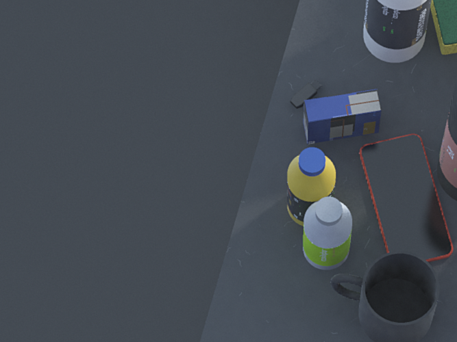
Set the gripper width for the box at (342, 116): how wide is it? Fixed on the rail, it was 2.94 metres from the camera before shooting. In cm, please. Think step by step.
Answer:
Depth ≈ 294.0 cm, as given
Endpoints: (304, 122), (381, 110)
Apparent span = √((381 - 304)² + (122 - 110)²) = 78 px
Focal length ≈ 1820 px
True span = depth · apparent span / focal length = 294.0 · 78 / 1820 = 12.6 cm
